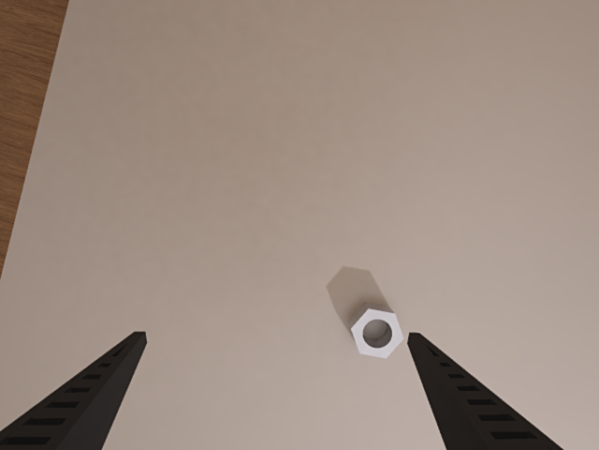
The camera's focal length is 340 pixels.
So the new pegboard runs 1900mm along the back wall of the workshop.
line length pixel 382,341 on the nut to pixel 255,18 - 296mm.
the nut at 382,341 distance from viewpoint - 294mm.
